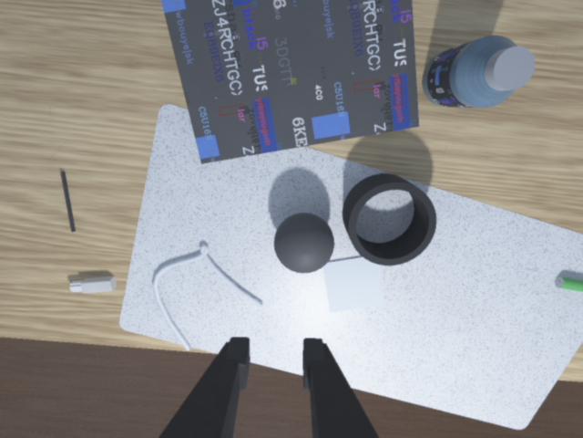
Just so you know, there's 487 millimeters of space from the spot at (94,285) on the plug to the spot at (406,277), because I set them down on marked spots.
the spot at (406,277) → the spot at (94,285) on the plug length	487 millimeters.
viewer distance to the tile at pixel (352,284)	566 millimeters.
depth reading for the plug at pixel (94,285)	551 millimeters.
